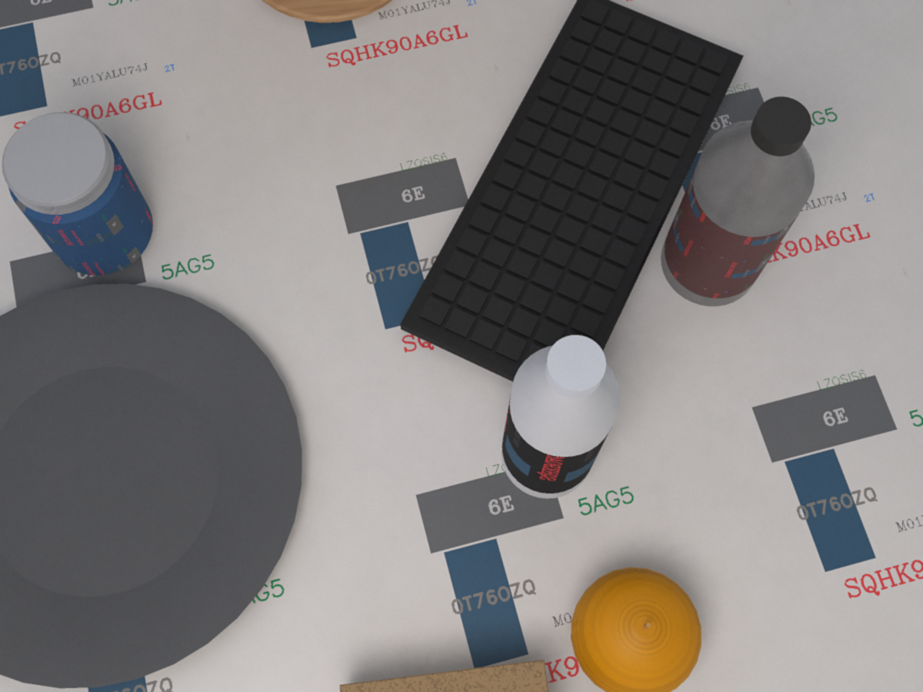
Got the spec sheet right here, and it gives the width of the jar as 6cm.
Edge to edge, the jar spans 6cm.
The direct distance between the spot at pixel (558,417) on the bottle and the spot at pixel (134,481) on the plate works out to 26cm.
